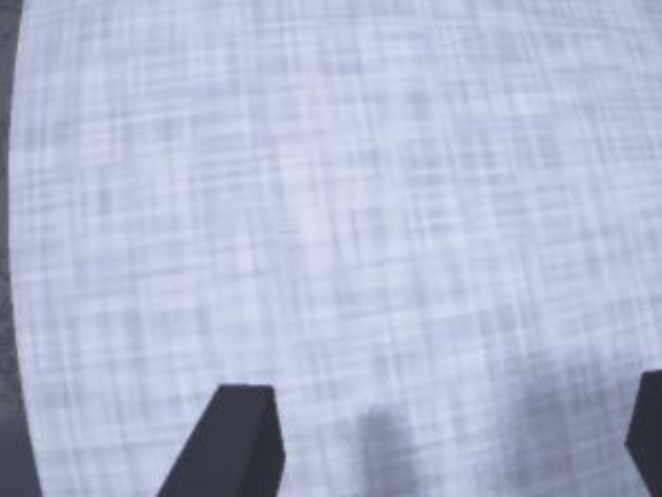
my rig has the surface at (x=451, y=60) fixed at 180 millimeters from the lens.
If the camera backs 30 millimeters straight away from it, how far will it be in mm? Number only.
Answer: 210
